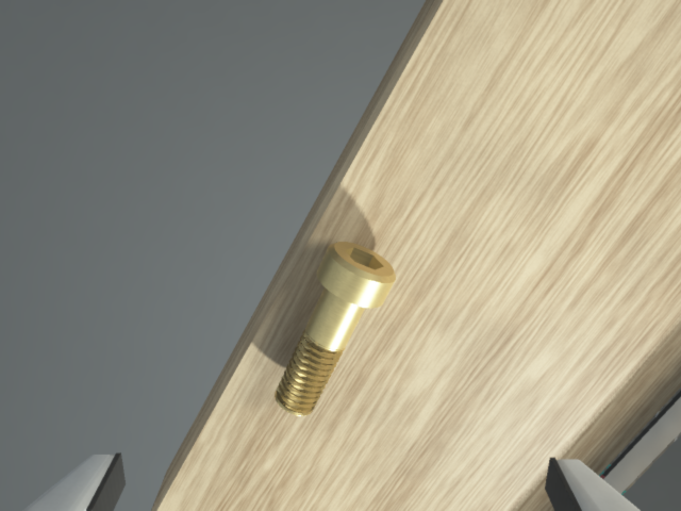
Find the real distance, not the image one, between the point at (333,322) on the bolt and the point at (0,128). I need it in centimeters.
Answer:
109.1cm
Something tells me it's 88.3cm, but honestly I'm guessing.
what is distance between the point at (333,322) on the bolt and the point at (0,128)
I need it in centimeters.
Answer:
109.1cm
